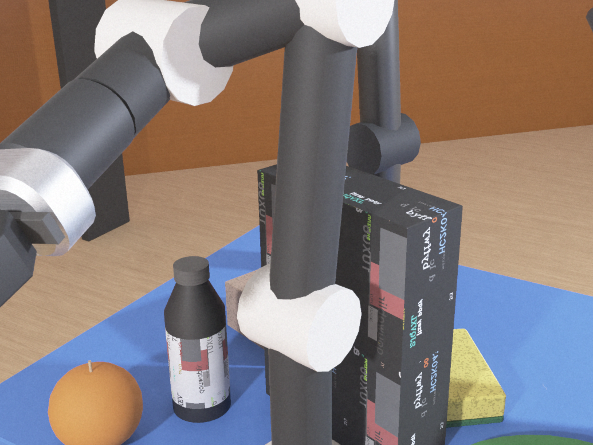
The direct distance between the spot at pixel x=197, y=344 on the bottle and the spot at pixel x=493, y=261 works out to 223 centimeters.
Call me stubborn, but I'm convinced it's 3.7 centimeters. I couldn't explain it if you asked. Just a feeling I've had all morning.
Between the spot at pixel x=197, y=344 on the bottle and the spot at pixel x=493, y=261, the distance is 223 centimeters.
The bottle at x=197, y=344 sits 66.2 centimeters from the camera.
